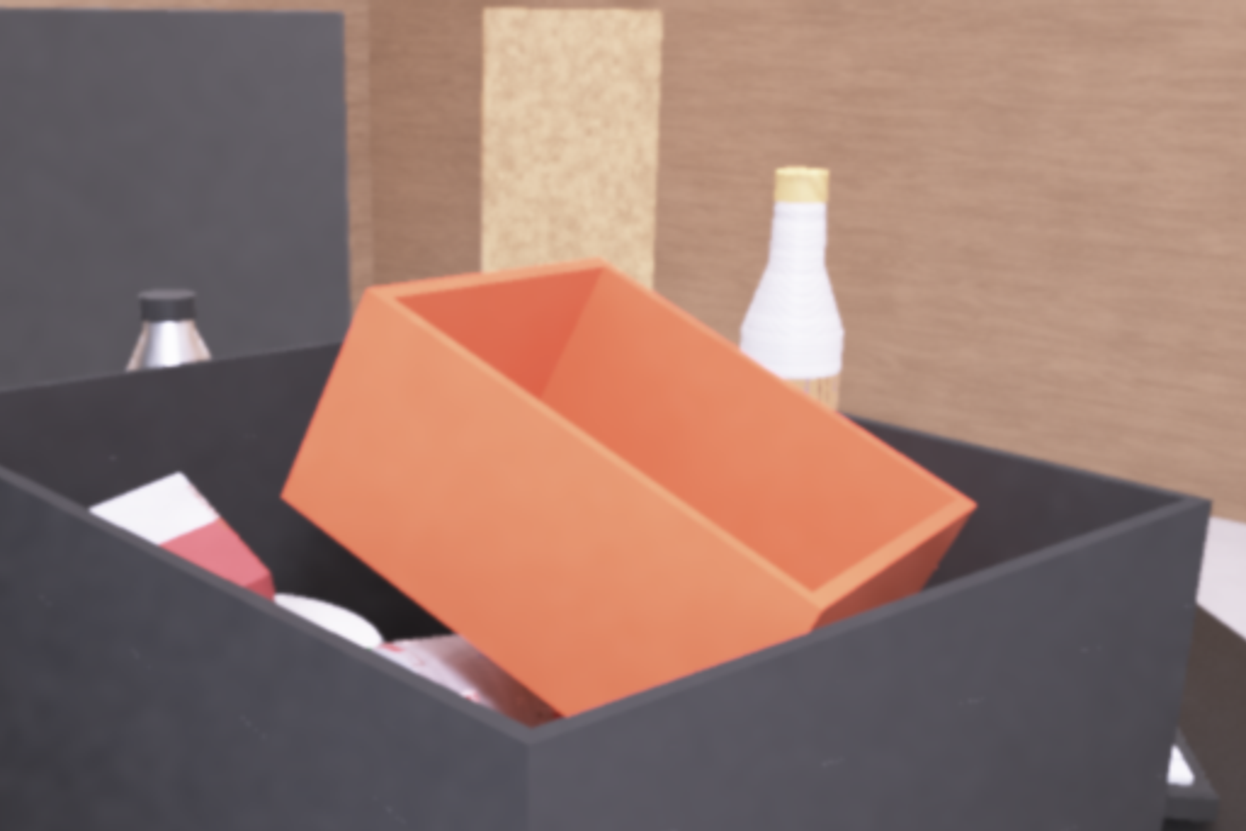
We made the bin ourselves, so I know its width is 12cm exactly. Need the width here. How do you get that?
Actual span ≈ 12.0 cm (your figure)
So the width is 12.0 cm.
